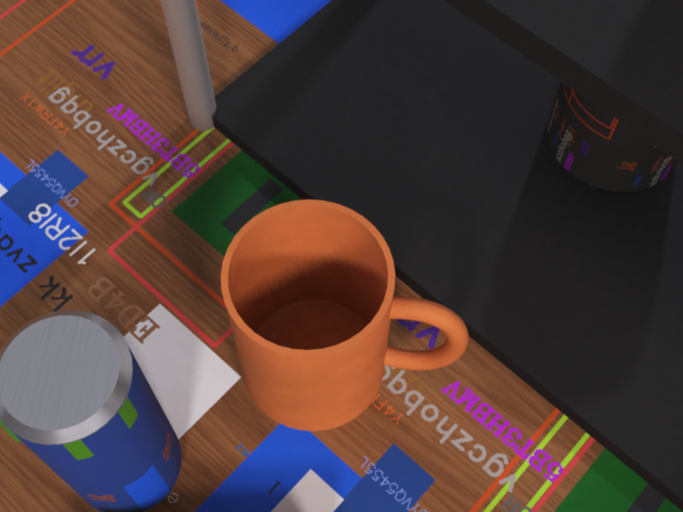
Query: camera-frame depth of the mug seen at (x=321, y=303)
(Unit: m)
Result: 0.506m
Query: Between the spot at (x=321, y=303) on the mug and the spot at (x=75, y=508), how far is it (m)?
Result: 0.16m
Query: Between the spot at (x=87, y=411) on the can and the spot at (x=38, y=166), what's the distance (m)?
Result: 0.246m
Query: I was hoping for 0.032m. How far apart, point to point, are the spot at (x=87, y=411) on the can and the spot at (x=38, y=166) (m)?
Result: 0.246m
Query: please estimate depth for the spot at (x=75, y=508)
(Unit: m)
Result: 0.461m
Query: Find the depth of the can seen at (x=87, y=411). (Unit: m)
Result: 0.344m
